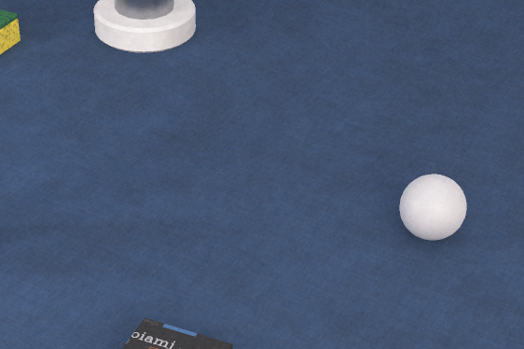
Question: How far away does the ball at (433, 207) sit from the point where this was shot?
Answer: 105.5 cm.

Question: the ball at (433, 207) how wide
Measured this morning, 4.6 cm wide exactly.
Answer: 4.6 cm.

